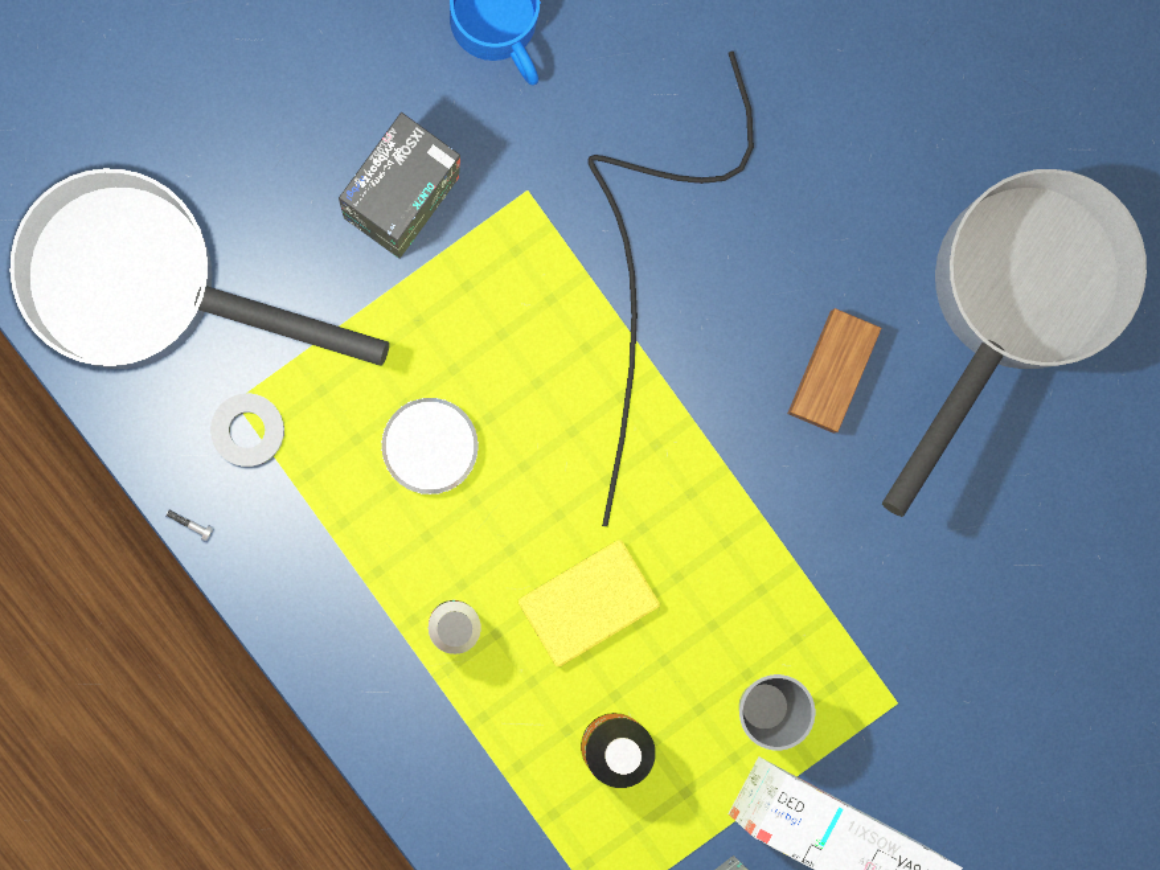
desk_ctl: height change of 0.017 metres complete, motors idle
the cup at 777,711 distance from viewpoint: 2.79 metres.
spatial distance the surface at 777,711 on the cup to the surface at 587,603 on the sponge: 0.2 metres.
